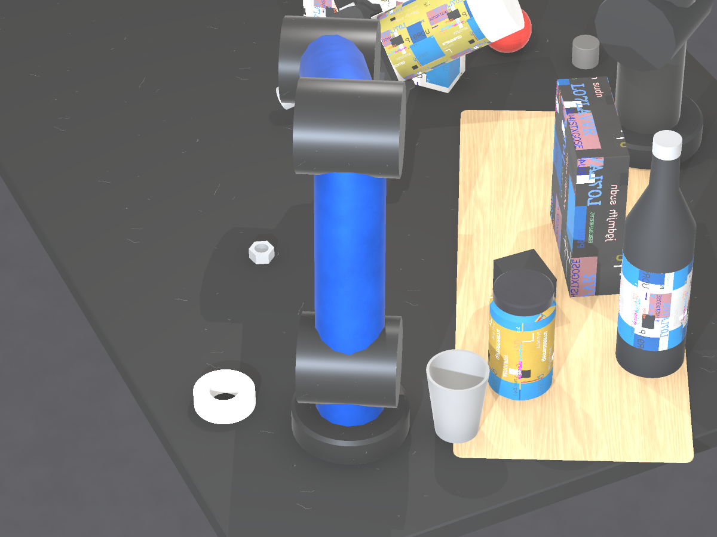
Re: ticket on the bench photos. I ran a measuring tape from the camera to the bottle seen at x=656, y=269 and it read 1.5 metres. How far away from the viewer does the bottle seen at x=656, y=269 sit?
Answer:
1.5 metres
